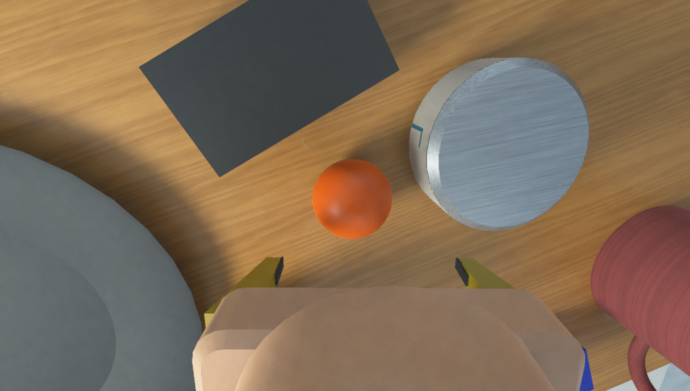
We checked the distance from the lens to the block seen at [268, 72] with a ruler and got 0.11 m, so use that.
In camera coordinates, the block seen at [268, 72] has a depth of 0.11 m.
